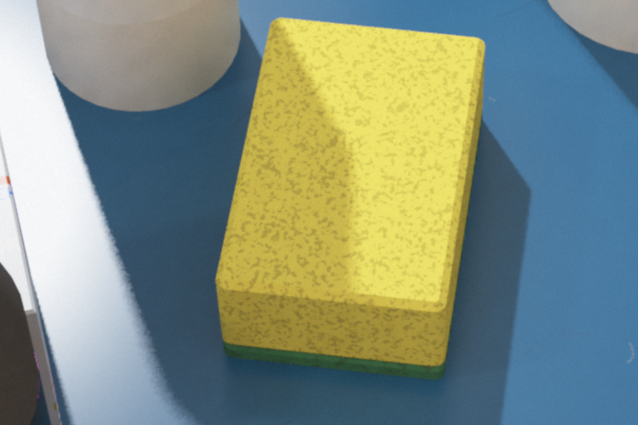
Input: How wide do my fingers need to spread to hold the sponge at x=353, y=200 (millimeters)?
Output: roughly 66 millimeters
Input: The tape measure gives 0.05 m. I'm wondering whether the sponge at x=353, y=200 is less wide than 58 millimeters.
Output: yes
